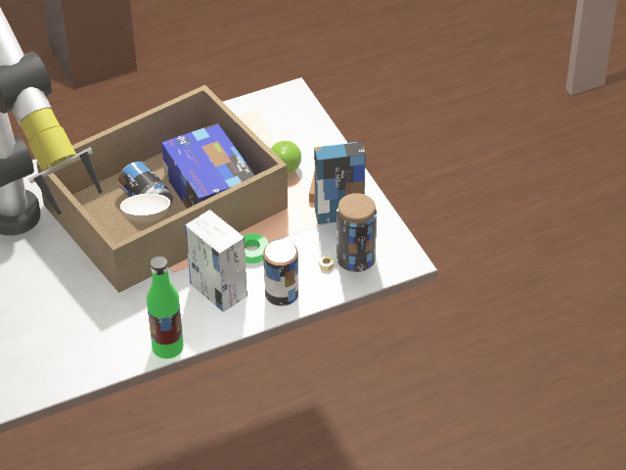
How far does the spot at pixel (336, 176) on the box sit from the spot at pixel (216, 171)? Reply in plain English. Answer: approx 0.8 ft
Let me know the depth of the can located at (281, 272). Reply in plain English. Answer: The camera is 10.5 ft from the can located at (281, 272).
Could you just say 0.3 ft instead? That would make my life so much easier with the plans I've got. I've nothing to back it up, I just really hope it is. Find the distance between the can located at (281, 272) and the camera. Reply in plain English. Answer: Depth: 10.5 ft.
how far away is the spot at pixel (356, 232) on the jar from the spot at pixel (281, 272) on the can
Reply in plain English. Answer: About 0.6 ft.
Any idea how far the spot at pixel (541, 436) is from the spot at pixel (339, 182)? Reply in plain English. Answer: Around 3.5 ft.
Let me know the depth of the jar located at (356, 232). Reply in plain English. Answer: I'd say 10.7 ft.
